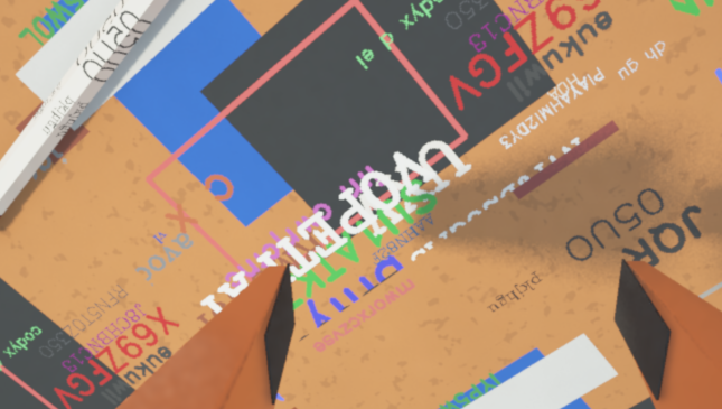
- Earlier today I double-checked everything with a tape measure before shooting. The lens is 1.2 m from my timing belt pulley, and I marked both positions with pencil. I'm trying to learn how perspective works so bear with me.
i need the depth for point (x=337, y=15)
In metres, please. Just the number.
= 0.167
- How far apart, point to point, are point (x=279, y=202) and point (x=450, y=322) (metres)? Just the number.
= 0.064
